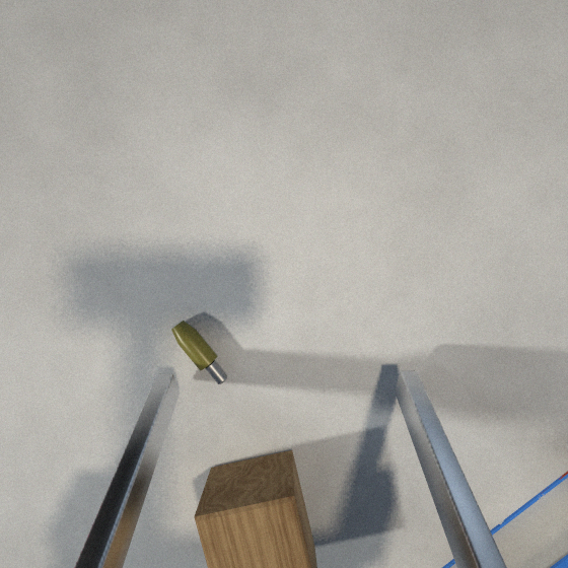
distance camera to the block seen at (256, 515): 4.7 in
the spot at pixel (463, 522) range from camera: 3.4 in
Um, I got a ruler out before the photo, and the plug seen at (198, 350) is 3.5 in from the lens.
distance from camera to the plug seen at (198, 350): 3.5 in
